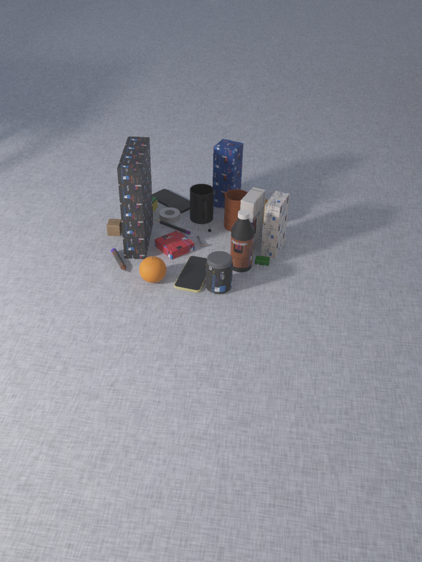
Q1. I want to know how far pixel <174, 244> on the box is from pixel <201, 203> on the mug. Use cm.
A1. 17.6 cm.

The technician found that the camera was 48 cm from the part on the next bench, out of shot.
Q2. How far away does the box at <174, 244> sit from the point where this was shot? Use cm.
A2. 170 cm.

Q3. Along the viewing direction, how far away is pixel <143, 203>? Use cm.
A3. 159.6 cm.

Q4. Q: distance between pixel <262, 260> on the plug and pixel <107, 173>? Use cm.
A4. 73.4 cm.

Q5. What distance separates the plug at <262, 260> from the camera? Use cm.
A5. 166.4 cm.

